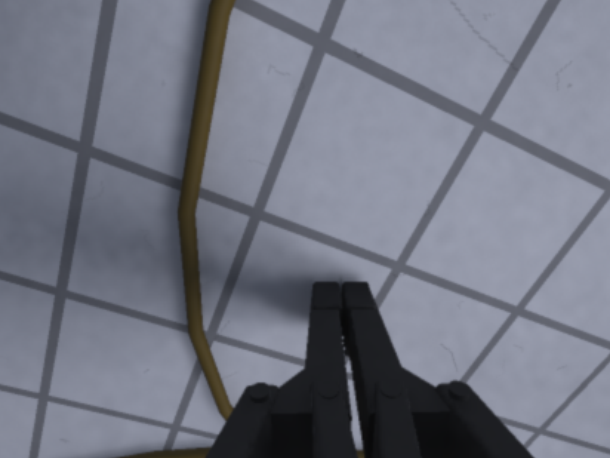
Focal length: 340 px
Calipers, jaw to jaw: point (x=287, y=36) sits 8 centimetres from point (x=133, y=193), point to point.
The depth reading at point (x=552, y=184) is 14 centimetres.
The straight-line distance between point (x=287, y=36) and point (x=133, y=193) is 8 centimetres.
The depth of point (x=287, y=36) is 12 centimetres.
